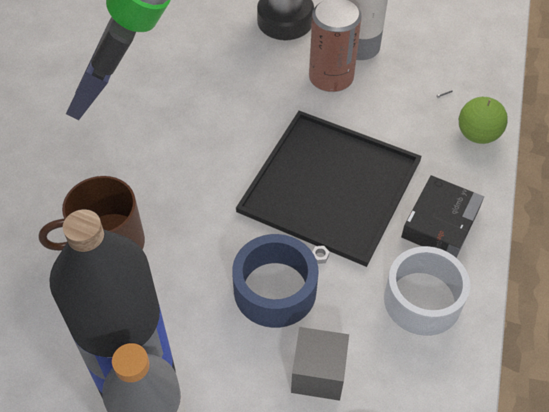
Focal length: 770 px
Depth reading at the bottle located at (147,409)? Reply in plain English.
Around 26.5 inches.
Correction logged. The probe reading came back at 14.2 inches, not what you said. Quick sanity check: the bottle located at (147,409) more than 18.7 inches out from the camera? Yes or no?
No.
